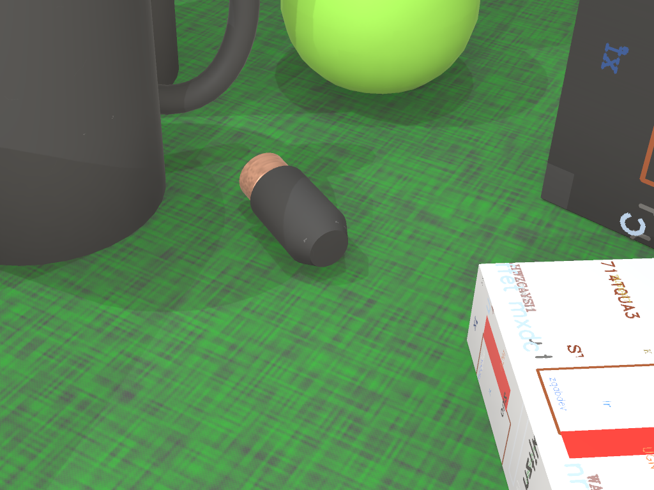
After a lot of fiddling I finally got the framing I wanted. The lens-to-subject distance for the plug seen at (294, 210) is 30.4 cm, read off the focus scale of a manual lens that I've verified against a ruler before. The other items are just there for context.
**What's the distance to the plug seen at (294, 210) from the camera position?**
30.4 cm.

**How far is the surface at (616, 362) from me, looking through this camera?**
24.1 cm.

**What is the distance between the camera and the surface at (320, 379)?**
27.5 cm.

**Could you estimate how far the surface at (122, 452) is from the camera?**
25.3 cm.

